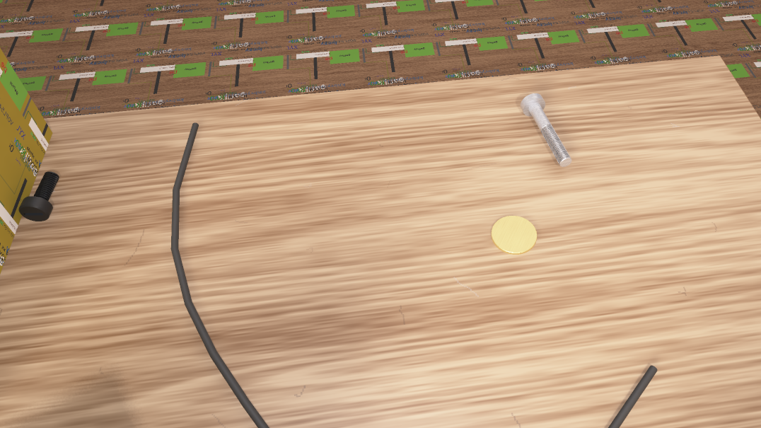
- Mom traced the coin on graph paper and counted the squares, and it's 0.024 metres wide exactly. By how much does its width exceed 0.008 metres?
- 0.016 metres.
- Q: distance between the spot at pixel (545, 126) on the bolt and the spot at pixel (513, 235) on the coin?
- 0.078 metres.
